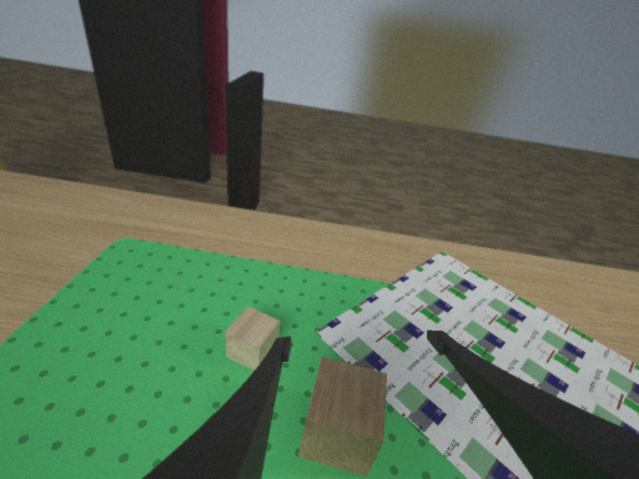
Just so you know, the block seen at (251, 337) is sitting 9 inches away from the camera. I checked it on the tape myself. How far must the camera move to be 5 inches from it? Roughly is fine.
4 inches
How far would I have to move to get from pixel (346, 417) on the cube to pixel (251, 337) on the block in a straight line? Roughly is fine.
3 inches
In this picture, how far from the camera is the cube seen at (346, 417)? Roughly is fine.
7 inches
